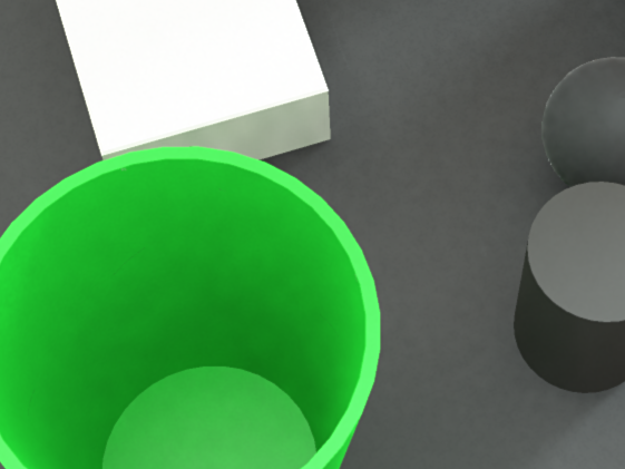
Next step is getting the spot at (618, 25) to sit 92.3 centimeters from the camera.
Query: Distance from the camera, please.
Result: about 53.2 centimeters
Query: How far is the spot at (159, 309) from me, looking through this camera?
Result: about 45.9 centimeters
